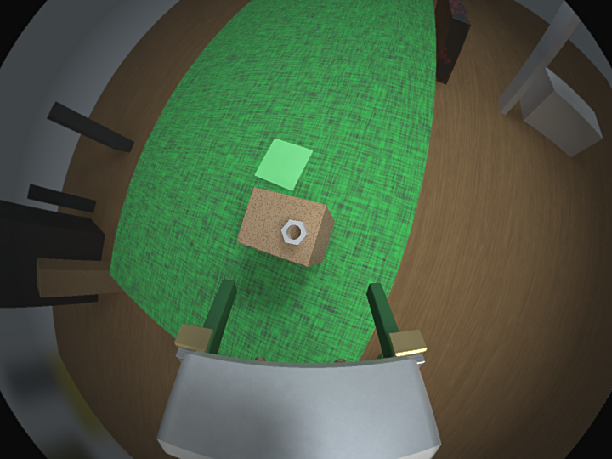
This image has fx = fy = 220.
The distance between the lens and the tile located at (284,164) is 29.9 cm.
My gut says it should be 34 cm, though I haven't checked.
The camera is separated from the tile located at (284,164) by 29.9 cm.
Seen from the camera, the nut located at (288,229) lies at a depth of 18.2 cm.
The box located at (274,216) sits 19.3 cm from the camera.
